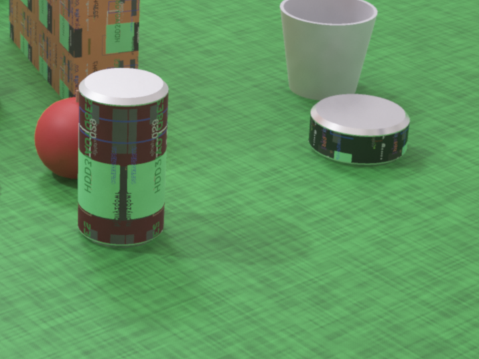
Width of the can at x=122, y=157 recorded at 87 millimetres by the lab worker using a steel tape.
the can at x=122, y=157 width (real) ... 87 millimetres.
